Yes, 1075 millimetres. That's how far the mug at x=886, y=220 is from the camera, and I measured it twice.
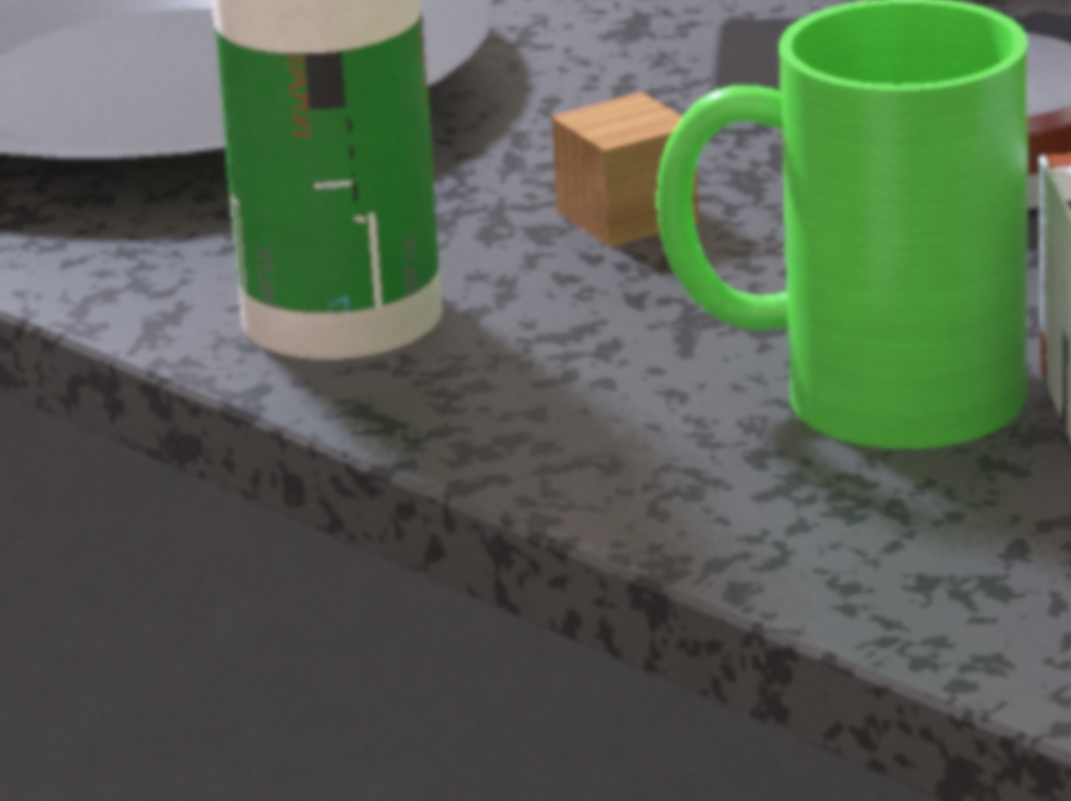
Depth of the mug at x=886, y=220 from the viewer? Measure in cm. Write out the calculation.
Distance ≈ 107.5 cm (your figure)
Answer: 107.5 cm
